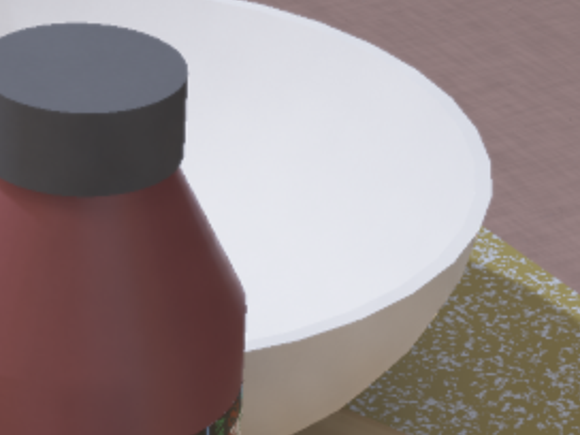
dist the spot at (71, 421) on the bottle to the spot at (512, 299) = 21.6 cm.
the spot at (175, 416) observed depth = 46.9 cm.
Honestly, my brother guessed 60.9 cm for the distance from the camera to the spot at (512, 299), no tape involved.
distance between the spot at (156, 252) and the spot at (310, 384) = 9.9 cm.
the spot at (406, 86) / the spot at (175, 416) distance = 18.3 cm.
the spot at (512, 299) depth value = 66.5 cm.
